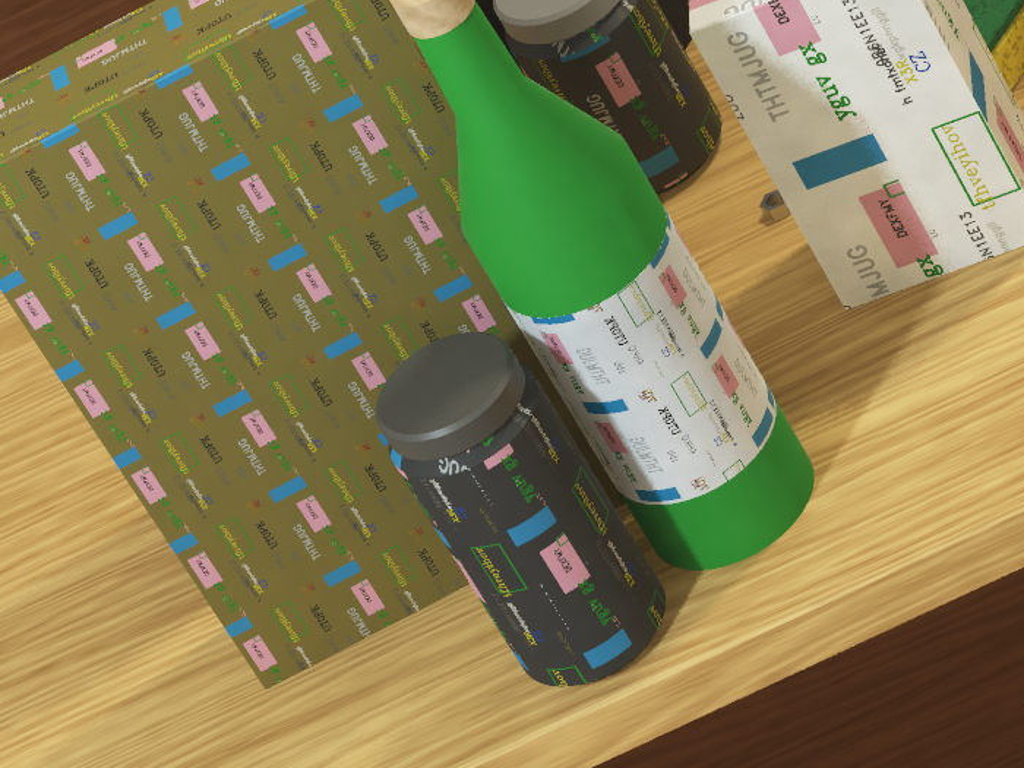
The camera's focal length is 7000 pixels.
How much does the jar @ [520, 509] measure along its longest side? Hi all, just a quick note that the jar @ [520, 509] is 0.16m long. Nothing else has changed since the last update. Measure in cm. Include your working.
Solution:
True size = 16.0 cm (given)
So the length is 16.0 cm.
